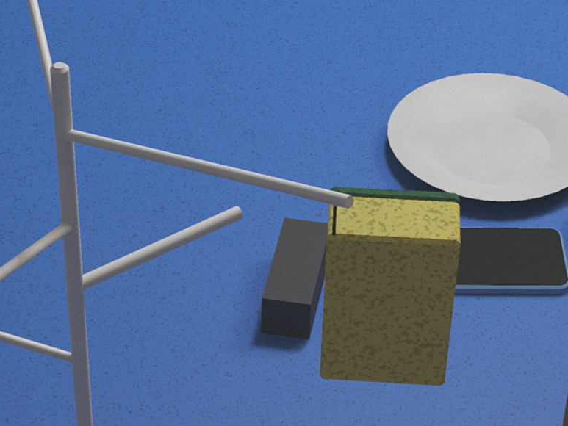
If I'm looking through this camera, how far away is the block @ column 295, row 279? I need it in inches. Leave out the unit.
58.7
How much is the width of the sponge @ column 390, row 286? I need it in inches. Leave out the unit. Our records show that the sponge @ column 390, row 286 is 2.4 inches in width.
2.4
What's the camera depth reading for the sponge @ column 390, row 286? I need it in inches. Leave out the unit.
36.2
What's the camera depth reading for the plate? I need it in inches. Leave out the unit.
66
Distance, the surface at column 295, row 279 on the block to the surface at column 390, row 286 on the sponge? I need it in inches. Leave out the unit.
22.6
